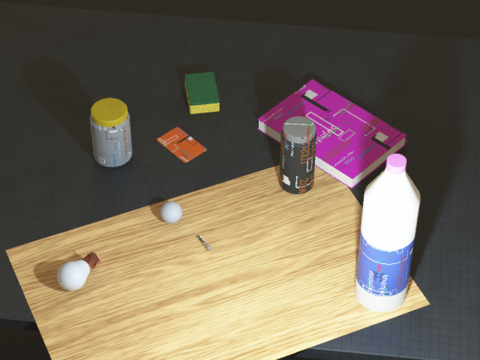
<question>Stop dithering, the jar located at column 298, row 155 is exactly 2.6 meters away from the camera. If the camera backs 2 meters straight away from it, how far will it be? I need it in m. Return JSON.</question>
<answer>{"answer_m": 4.6}</answer>
